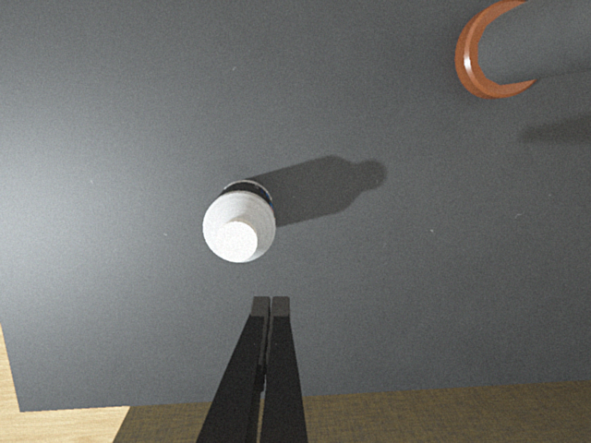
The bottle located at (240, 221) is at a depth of 9.9 inches.
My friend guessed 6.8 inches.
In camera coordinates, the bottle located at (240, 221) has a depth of 9.9 inches.
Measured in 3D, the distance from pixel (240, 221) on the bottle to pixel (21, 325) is 12.5 inches.
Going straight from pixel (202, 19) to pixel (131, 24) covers 2.6 inches.
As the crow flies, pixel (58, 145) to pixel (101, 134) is 1.7 inches.
